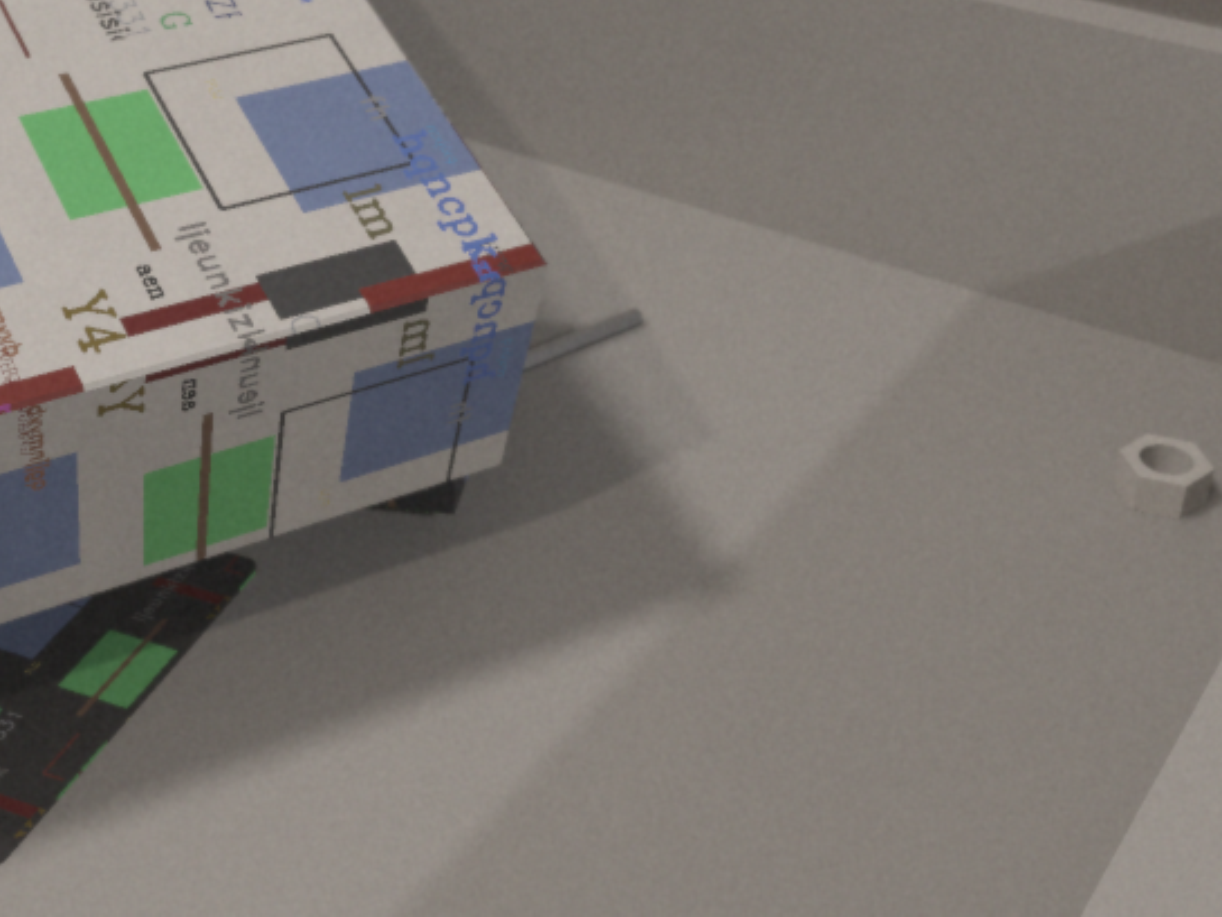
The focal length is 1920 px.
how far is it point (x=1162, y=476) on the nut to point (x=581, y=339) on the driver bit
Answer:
12.9 centimeters
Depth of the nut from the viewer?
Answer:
38.3 centimeters
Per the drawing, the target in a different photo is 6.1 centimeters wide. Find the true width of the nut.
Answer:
1.8 centimeters
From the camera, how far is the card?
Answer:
33.8 centimeters
